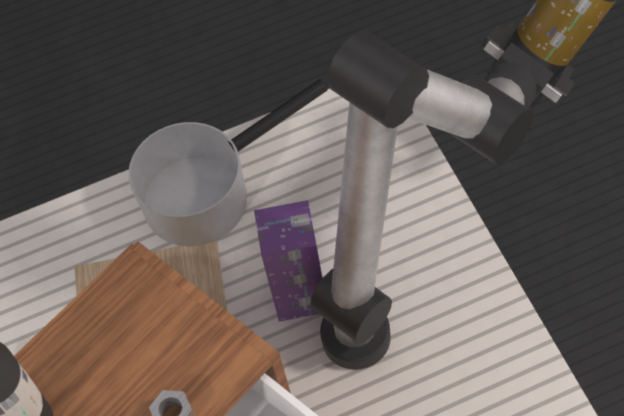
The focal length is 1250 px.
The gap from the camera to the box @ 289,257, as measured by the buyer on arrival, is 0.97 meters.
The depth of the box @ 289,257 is 0.97 meters.
